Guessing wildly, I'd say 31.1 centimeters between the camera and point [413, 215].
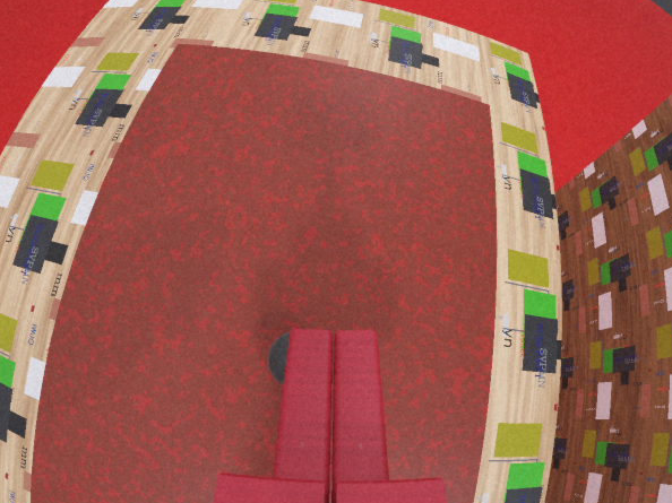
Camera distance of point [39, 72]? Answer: 117.3 centimeters
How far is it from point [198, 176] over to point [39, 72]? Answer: 166.6 centimeters
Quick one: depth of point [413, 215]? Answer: 31.9 centimeters
